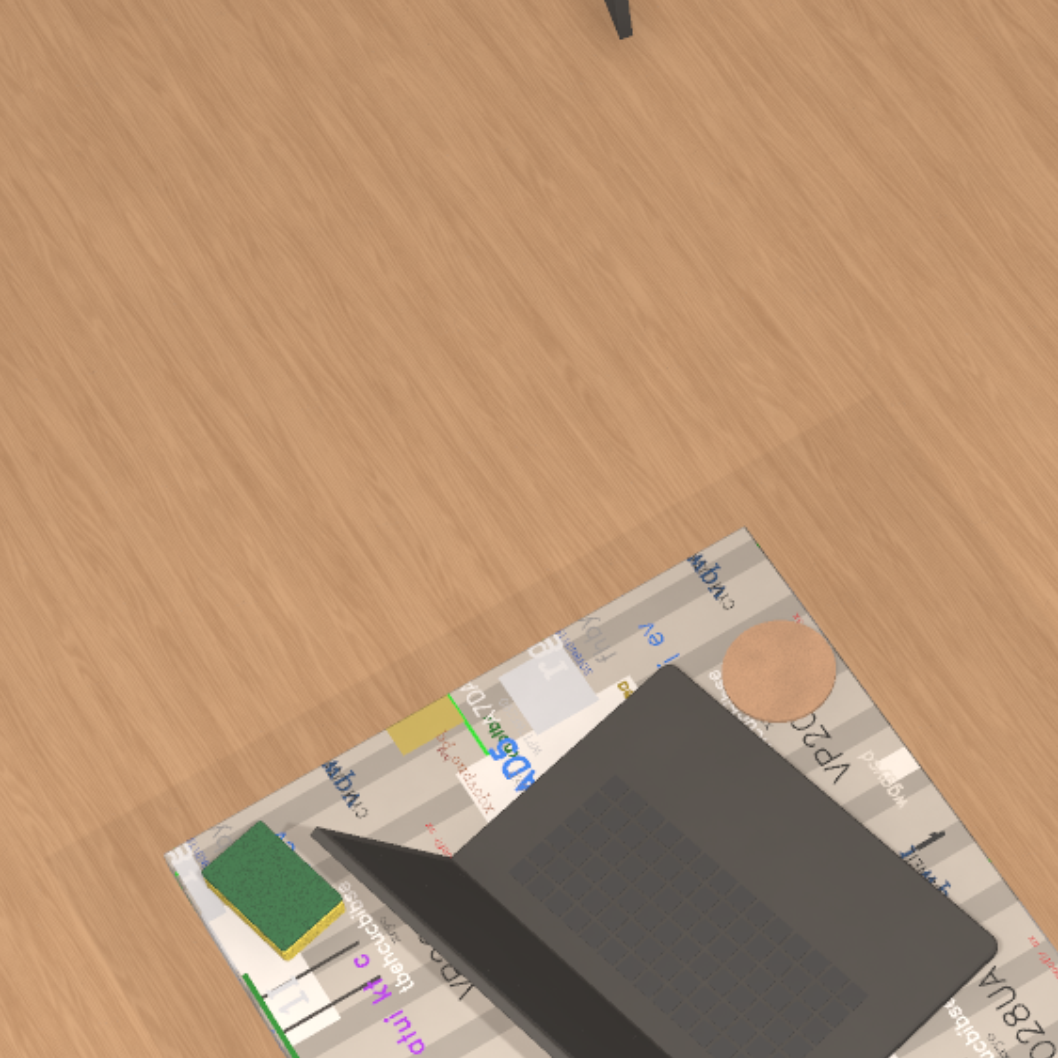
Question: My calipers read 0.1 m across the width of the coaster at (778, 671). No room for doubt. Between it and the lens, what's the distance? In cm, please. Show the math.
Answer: Actual span ≈ 10.0 cm (from the question)
Endpoints: (721, 672), (834, 672)
Span in the image = 834 − 721 = 113 px
Focal length ≈ 4030 px
Distance from the camera = focal length × actual span / span in the image = 4030 × 10.0 / 113 = 356.6 cm
